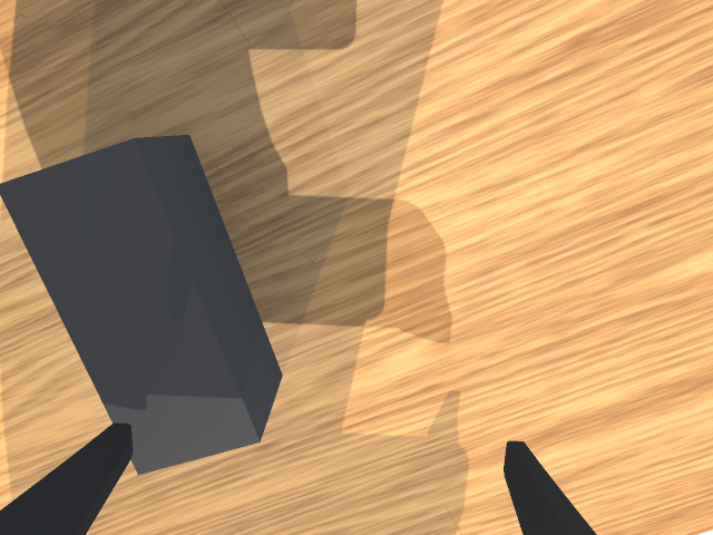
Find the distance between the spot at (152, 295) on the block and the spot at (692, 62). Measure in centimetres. 18.8
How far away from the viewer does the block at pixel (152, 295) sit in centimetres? 15
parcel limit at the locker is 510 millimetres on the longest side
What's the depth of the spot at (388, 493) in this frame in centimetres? 22
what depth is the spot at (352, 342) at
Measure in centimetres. 20.2
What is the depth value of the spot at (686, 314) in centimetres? 19.6
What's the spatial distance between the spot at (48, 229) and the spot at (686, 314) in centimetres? 21.9
